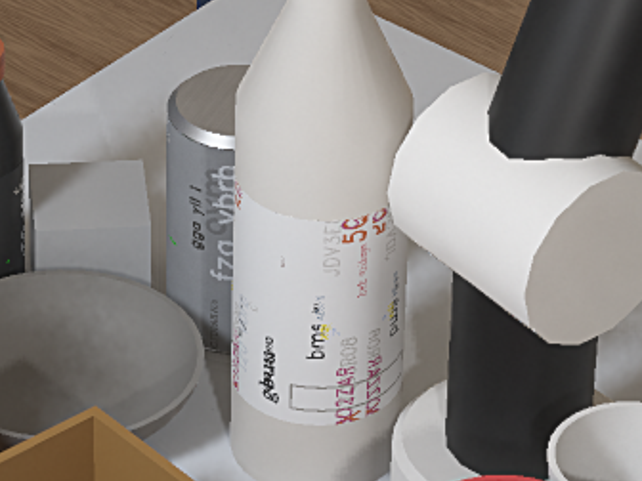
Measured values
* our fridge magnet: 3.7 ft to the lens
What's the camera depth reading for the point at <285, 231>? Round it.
I'd estimate 7 ft.

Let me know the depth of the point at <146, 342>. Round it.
Roughly 7 ft.

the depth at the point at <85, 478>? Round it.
The depth is 7 ft.

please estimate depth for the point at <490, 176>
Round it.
Roughly 7 ft.

